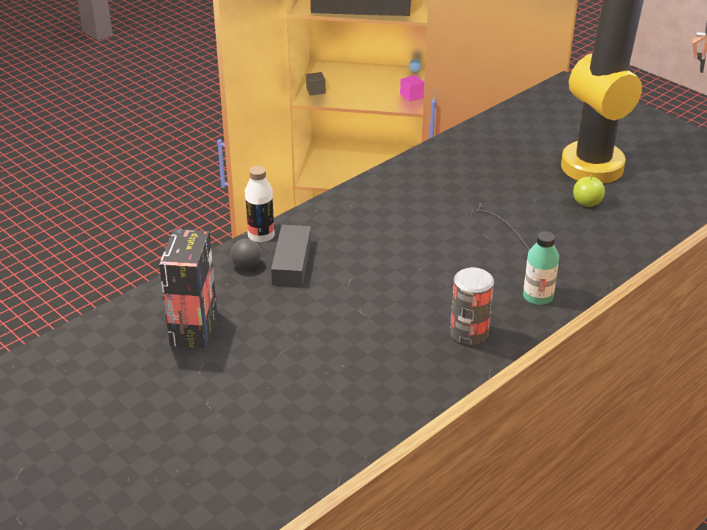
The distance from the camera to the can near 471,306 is 1.78 m.
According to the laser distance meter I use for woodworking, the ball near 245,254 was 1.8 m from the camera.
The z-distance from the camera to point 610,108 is 1.95 m.
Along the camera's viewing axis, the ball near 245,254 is 1.8 m out.
